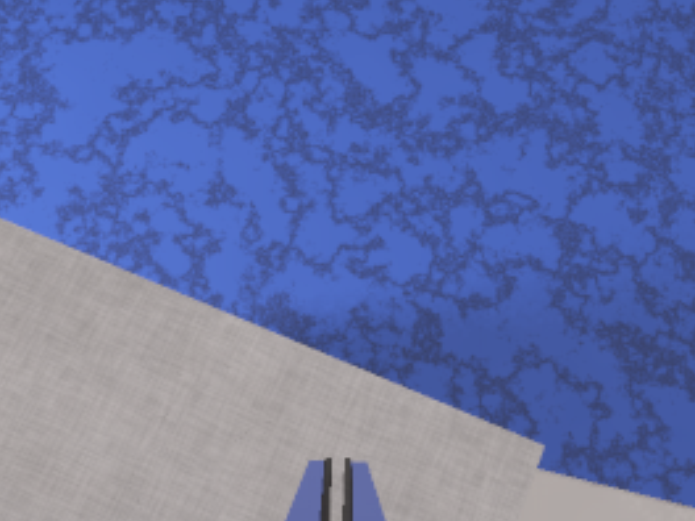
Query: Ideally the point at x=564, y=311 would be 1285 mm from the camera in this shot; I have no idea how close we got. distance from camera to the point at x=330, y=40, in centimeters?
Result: 126.7 centimeters
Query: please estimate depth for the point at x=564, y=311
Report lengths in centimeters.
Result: 107.7 centimeters
